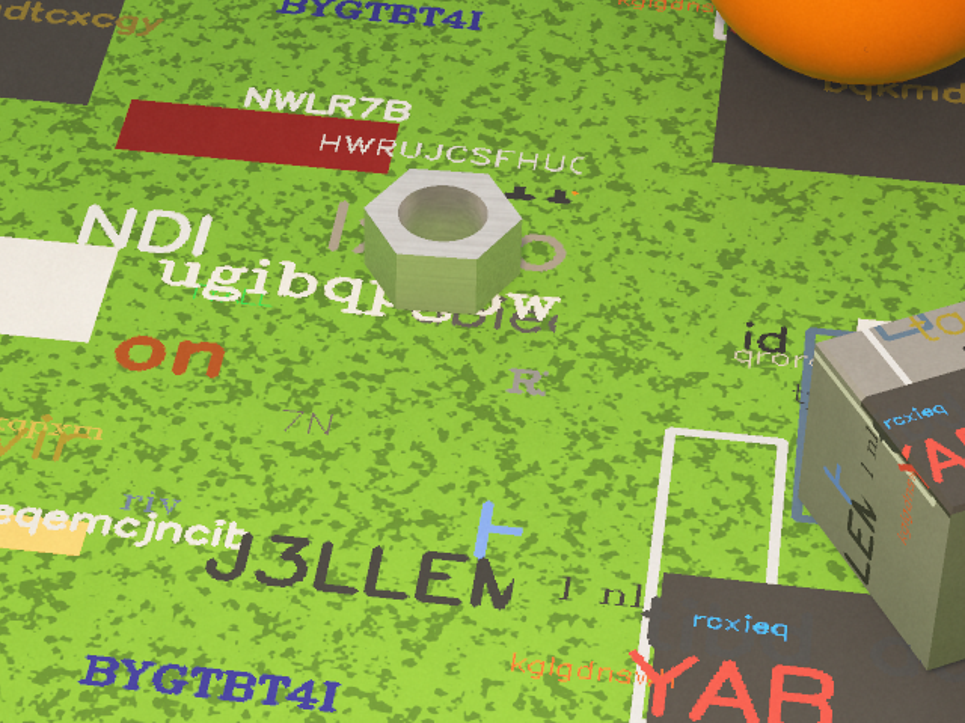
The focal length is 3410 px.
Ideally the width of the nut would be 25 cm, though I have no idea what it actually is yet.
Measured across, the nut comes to 3 cm.
